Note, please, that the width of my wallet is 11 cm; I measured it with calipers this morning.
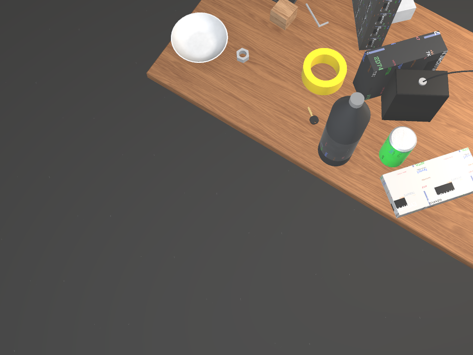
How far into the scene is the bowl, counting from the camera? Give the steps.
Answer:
True size ≈ 15.1 cm
Edges: (171, 37), (227, 37)
Size in the image = 227 - 171 = 56 px
Focal length ≈ 630 px
Distance = focal length * true size / size in the image = 630 * 15.1 / 56 = 169.9 cm
